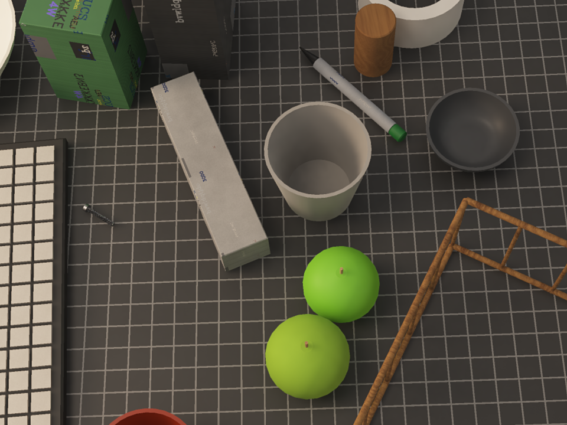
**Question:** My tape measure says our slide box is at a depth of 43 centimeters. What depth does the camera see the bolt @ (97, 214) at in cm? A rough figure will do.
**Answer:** 89

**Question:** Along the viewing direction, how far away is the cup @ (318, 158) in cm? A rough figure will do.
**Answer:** 91

